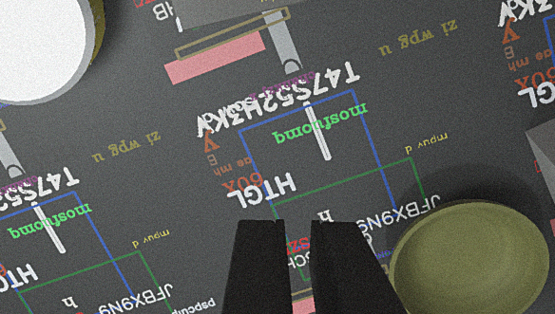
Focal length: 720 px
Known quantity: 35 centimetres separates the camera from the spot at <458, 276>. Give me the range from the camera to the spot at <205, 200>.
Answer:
roughly 33 centimetres
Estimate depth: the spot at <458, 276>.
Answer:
35 centimetres
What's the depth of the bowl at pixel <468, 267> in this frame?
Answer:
roughly 35 centimetres
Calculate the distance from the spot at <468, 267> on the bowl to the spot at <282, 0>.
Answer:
roughly 17 centimetres
